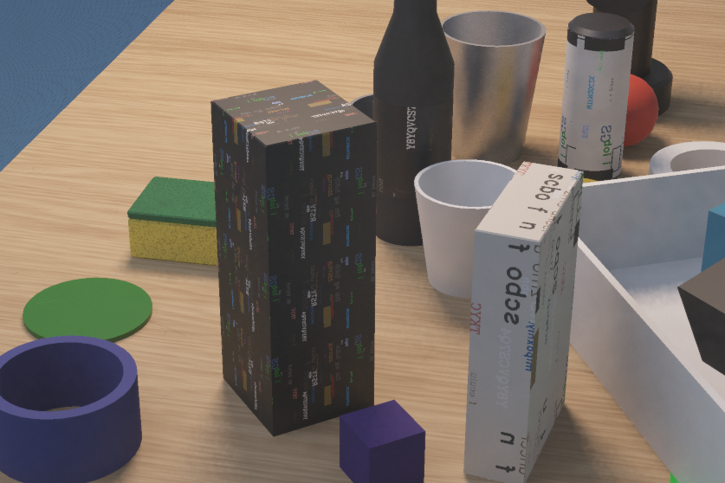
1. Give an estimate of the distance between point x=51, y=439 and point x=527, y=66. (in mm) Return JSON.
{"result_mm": 550}
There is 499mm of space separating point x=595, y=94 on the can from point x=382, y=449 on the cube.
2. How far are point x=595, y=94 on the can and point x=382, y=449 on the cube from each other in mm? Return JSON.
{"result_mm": 499}
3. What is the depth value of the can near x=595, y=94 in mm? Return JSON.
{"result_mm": 1325}
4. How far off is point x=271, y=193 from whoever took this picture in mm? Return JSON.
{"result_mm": 934}
